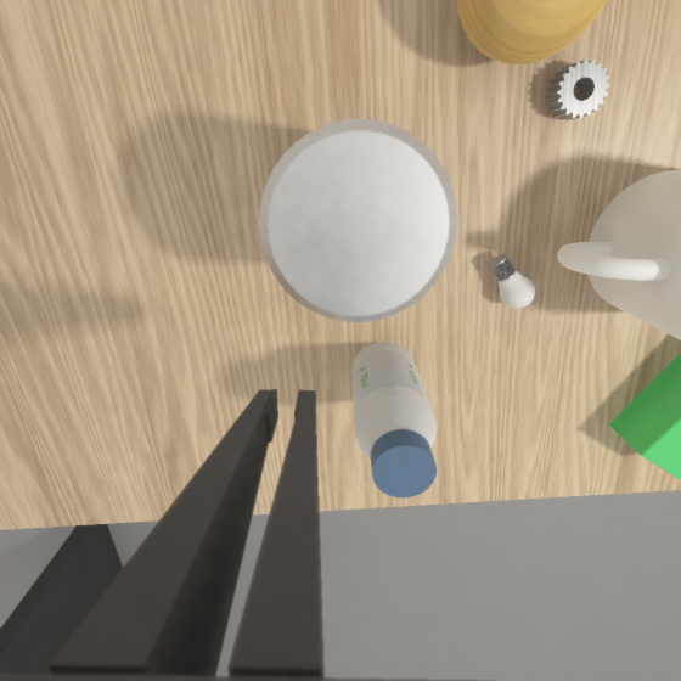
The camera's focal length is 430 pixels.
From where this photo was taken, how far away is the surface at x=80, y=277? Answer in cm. 27.7cm
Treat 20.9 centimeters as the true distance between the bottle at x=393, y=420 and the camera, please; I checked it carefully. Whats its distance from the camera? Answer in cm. 20.9cm
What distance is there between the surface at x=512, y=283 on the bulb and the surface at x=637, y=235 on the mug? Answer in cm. 6.4cm
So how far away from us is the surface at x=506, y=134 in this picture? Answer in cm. 24.1cm
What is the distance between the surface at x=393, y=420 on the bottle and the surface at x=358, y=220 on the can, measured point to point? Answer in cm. 10cm
